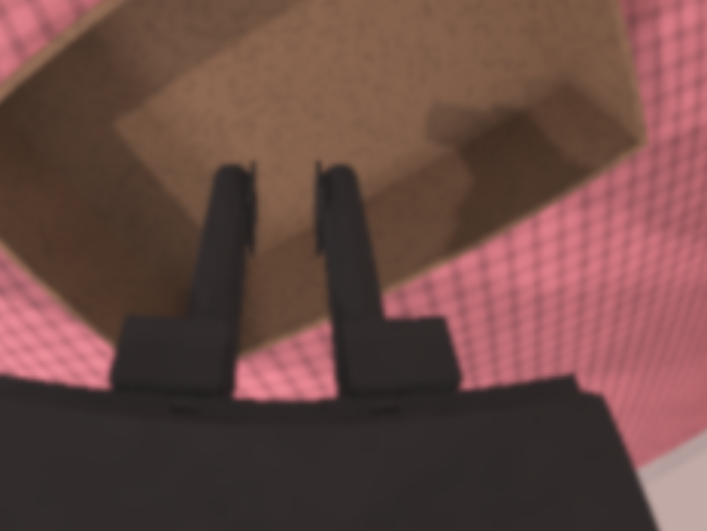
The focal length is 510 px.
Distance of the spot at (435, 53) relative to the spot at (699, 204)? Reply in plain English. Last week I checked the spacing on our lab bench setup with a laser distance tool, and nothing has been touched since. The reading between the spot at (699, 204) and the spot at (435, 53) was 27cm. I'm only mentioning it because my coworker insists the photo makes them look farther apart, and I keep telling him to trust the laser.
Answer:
Straight line: 27cm.
